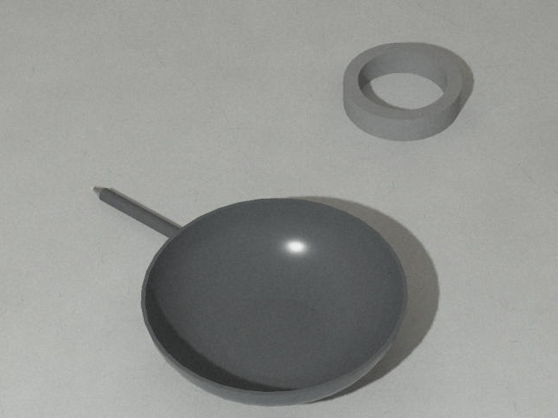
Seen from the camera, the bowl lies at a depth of 1.28 m.
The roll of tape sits 1.4 m from the camera.
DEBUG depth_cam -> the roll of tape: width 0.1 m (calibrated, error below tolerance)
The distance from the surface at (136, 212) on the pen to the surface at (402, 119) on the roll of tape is 0.24 m.
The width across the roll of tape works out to 0.1 m.
